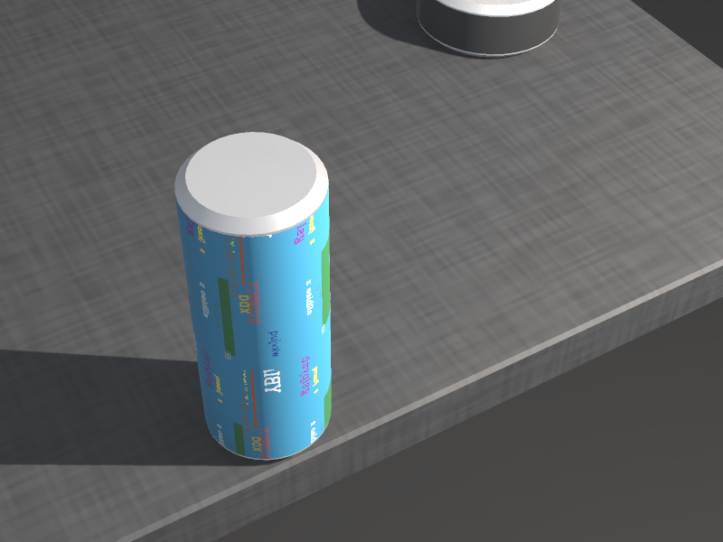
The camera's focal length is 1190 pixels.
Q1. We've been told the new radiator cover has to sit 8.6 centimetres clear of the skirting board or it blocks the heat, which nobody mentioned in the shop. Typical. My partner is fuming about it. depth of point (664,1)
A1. 240.1 centimetres.

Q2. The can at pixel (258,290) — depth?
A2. 41.1 centimetres.

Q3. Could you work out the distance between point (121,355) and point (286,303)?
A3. 13.5 centimetres.

